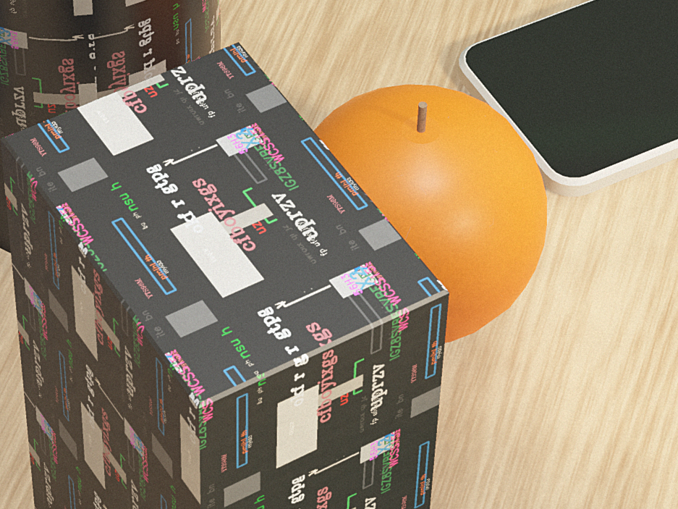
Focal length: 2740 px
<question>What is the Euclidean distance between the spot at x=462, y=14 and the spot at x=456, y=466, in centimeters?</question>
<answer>Close to 19 cm.</answer>
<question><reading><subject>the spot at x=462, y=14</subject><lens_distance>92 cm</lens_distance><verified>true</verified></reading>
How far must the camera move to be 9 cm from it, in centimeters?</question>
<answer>That would be 83 cm.</answer>
